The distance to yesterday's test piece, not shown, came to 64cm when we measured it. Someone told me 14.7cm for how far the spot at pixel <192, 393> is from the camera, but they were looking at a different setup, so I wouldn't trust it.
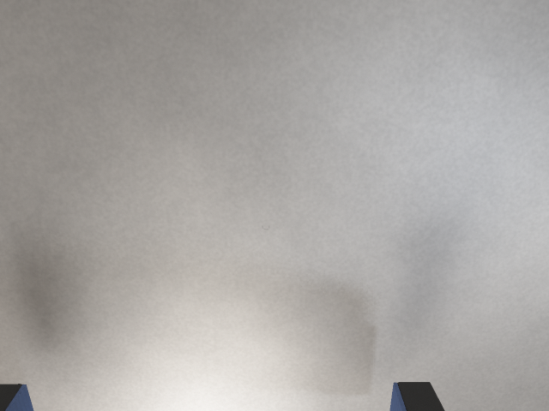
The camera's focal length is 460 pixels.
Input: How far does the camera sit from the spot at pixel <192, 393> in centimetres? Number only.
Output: 10.9
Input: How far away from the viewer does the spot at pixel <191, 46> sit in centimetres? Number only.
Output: 7.9
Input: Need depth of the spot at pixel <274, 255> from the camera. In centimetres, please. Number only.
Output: 9.5
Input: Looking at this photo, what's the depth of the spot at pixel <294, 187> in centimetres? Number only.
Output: 8.9
